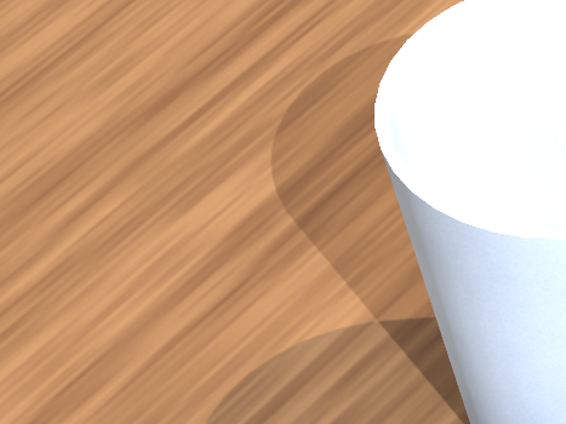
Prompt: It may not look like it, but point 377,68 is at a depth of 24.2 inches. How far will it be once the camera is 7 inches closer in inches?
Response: 17.2 inches

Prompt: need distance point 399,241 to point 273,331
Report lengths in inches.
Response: 1.3 inches

